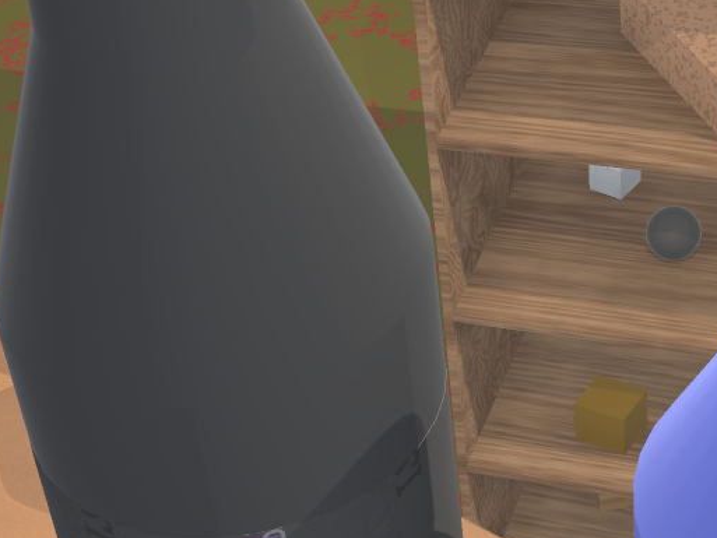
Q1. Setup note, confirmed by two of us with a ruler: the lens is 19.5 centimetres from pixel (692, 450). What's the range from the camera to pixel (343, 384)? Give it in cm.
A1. 20

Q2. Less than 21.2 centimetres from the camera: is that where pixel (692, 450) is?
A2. Yes.

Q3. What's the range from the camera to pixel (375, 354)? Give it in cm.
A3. 20.2

